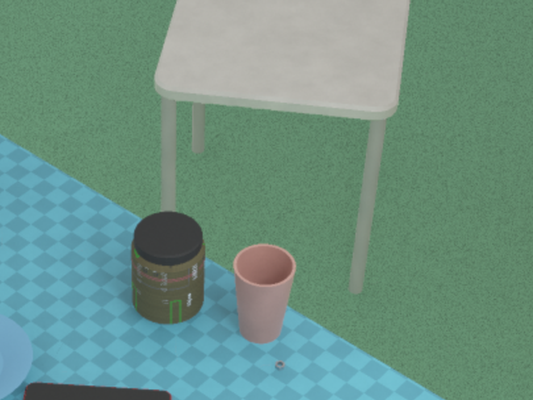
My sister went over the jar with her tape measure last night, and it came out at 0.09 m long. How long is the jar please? The span of the jar along its longest direction is 0.09 m.
